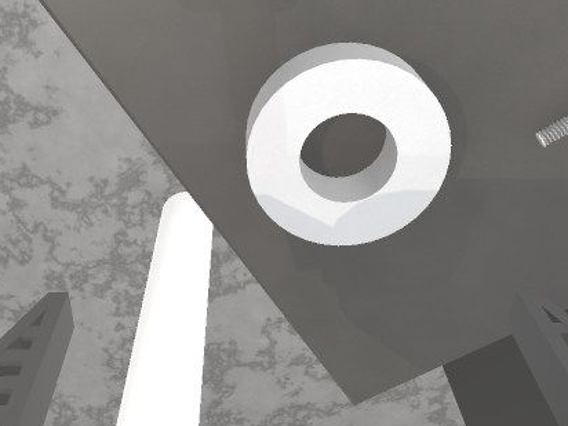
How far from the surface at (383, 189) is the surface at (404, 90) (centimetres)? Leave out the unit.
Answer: 3.5
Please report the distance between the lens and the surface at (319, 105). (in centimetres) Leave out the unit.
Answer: 20.4
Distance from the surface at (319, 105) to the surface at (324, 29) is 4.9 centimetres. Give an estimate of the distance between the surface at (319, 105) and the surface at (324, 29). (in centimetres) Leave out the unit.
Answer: 4.9
